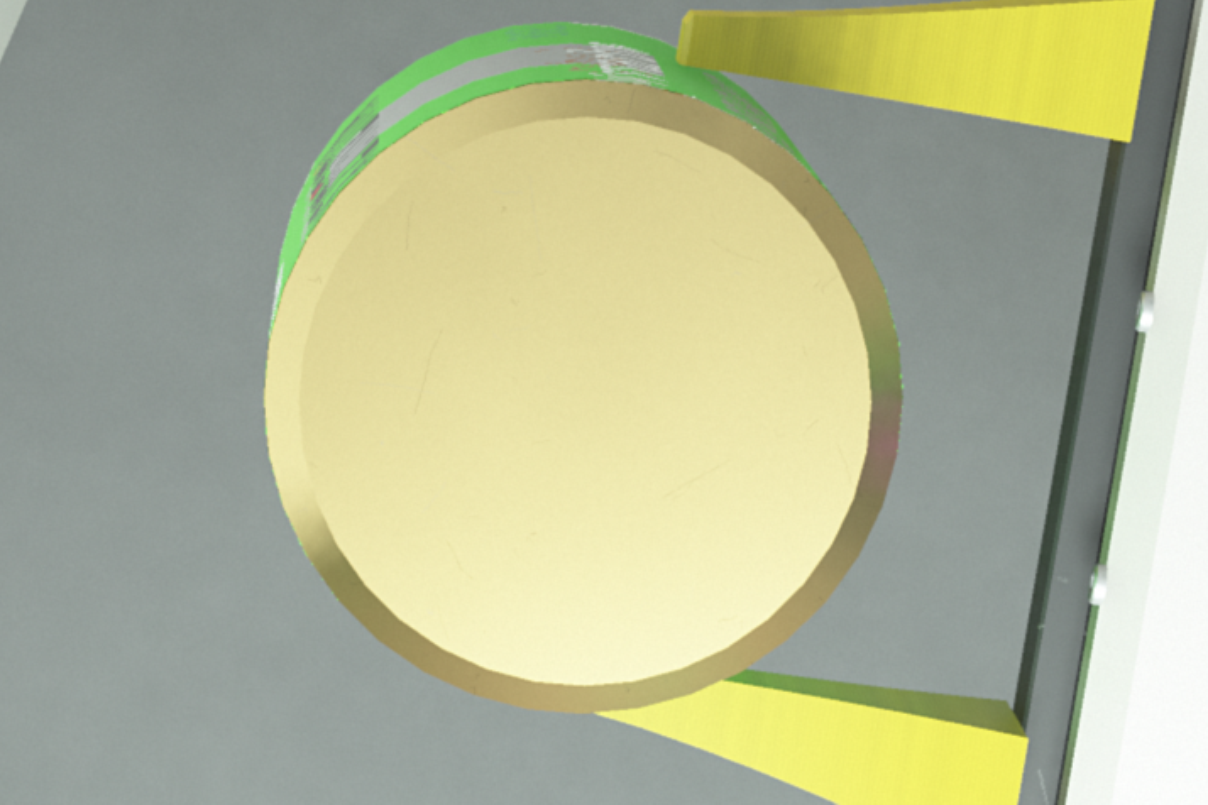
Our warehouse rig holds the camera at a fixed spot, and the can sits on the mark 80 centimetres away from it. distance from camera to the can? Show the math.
Depth = 80.0 cm (given)
No estimate is needed, so the answer is 80.0 cm.
